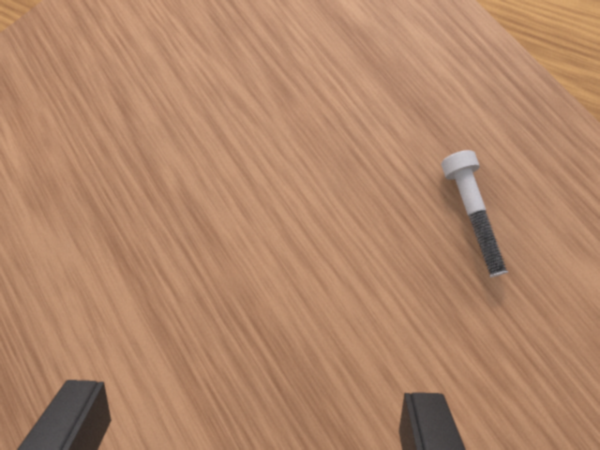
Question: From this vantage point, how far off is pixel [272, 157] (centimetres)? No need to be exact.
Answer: 19

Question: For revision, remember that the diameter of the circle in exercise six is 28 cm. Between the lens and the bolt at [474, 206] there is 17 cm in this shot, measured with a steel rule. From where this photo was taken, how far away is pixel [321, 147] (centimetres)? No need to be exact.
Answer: 20

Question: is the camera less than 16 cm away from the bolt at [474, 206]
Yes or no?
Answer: No.

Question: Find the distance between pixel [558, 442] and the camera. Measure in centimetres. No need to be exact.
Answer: 16

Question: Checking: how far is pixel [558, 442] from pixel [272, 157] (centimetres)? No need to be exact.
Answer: 14

